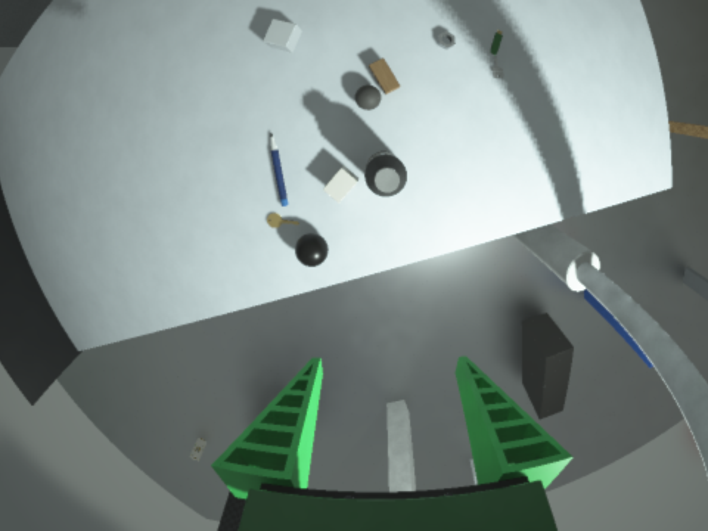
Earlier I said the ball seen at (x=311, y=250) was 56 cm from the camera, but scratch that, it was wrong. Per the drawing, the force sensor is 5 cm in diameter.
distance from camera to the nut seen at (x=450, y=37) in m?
Approx. 0.371 m.
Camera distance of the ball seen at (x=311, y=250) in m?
Approx. 0.486 m.
